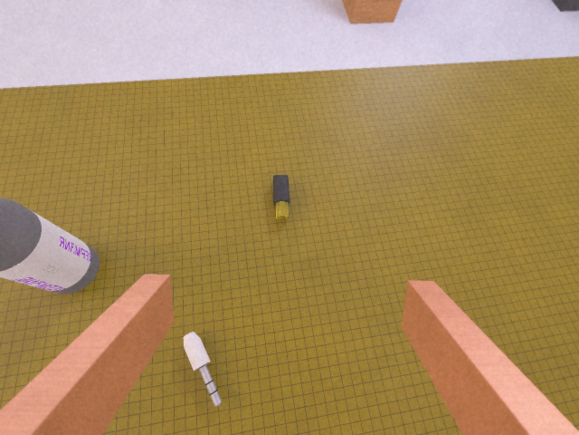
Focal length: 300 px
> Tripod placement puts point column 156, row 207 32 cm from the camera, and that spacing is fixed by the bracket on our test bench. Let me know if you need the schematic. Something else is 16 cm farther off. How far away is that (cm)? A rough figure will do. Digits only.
48
